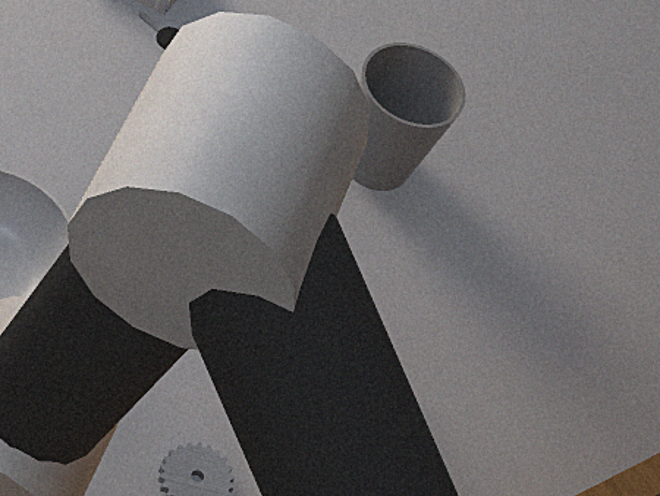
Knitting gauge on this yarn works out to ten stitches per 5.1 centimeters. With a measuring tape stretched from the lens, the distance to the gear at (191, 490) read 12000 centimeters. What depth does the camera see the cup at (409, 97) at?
Roughly 140.5 centimeters
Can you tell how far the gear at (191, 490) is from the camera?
I think there's been a mix-up: it looks like 118.3 centimeters, not 12000 centimeters.
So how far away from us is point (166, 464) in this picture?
Roughly 119 centimeters
